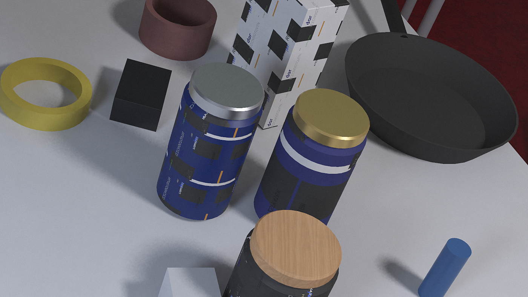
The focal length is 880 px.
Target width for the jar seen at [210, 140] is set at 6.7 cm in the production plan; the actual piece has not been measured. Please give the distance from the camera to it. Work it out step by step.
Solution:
Physical size ≈ 7.6 cm
Endpoints: (172, 129), (246, 153)
Apparent size = sqrt((246 - 172)^2 + (153 - 129)^2) = 78 px
Distance from the camera = focal length * physical size / apparent size = 880 * 7.6 / 78 = 85.7 cm
